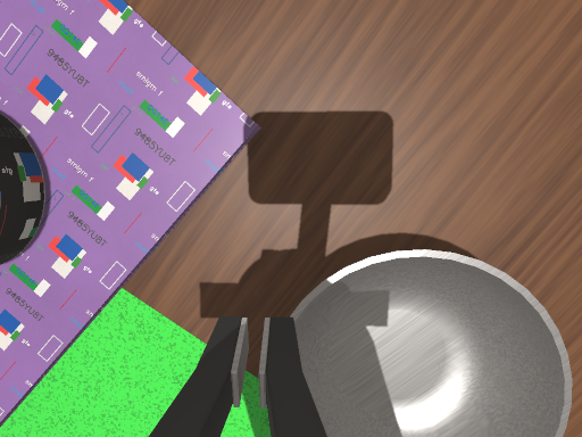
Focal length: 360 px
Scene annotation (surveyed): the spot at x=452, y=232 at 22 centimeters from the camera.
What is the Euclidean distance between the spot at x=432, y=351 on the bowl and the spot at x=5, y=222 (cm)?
25.3 cm.
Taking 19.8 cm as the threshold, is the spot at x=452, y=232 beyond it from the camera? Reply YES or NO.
YES.
